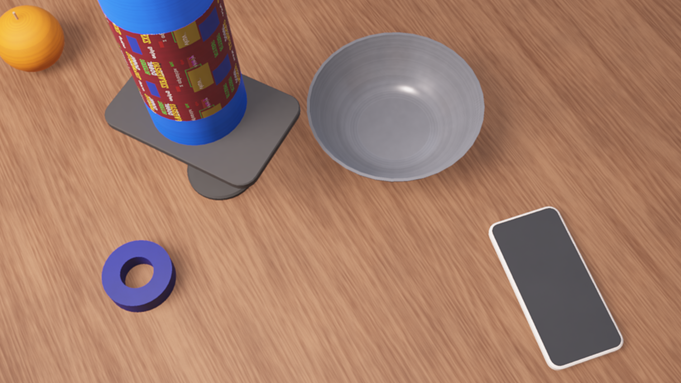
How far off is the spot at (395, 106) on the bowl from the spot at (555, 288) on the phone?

approx 25.3 cm

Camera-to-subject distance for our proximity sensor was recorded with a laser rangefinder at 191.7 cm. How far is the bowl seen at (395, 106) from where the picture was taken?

Roughly 84.5 cm.

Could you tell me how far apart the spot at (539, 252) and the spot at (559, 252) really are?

Estimated: 1.9 cm.

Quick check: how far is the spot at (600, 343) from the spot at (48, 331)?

Roughly 51.2 cm.

